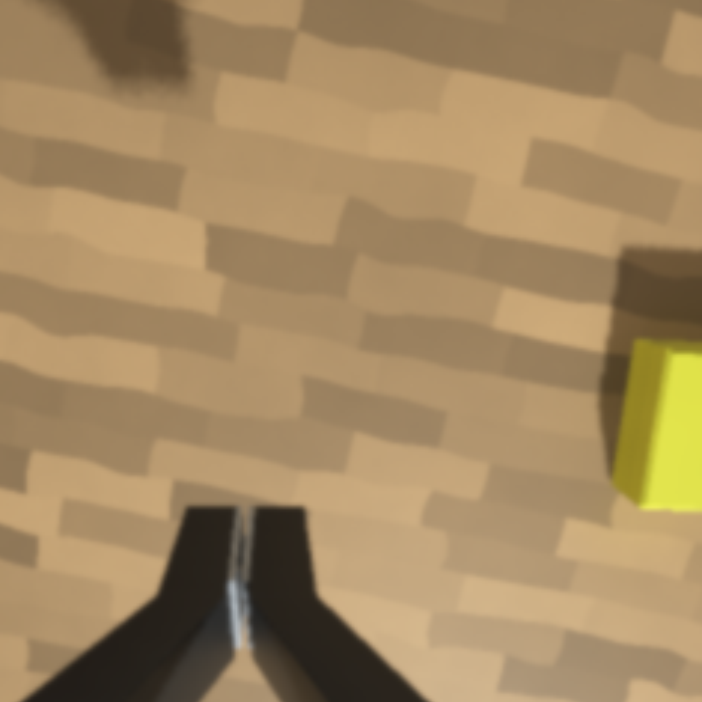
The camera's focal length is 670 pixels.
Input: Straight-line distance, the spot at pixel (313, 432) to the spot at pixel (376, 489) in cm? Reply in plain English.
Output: The Euclidean distance from the spot at pixel (313, 432) to the spot at pixel (376, 489) measures 2.6 centimeters.
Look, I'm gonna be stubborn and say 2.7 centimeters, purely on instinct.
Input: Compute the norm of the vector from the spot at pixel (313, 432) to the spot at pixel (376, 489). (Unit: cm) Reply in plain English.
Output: The Euclidean distance from the spot at pixel (313, 432) to the spot at pixel (376, 489) measures 2.6 centimeters.
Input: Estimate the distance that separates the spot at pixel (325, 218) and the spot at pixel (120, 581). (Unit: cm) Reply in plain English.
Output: From the spot at pixel (325, 218) to the spot at pixel (120, 581) it is 12.8 centimeters.
